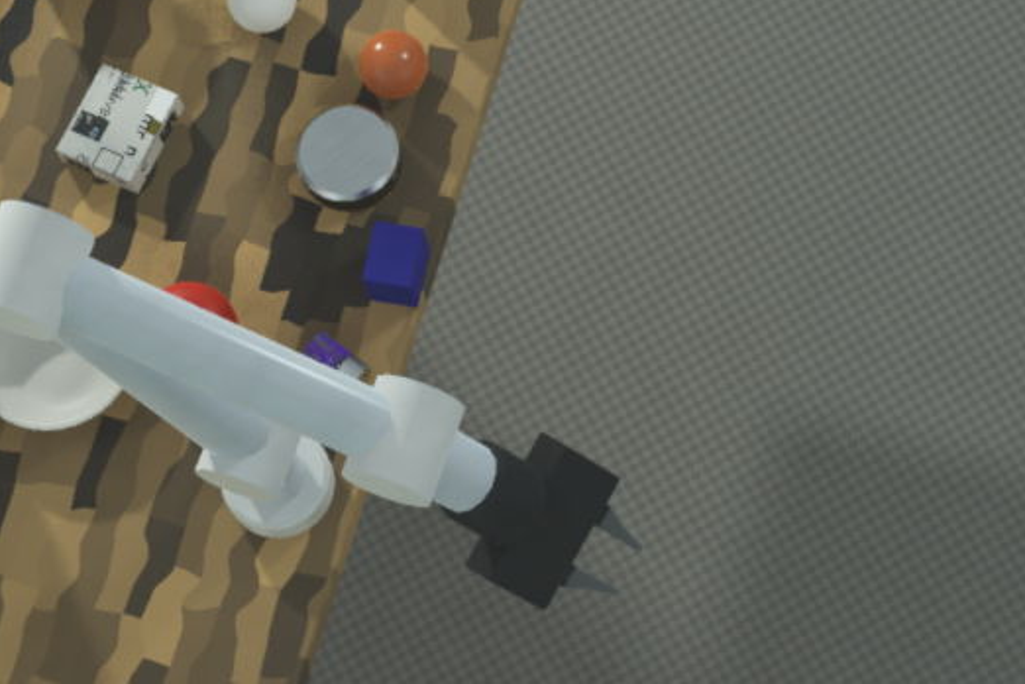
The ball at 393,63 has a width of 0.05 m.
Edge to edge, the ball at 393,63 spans 0.05 m.
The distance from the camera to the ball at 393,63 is 2.23 m.
